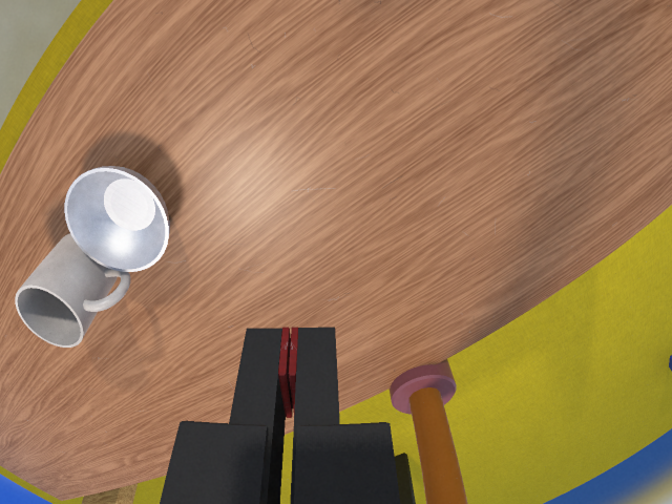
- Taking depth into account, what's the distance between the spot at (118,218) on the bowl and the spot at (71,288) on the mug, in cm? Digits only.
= 8.1
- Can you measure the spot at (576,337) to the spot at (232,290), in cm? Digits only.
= 168.9
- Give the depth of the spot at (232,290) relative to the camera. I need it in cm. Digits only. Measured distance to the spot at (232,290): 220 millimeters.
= 22
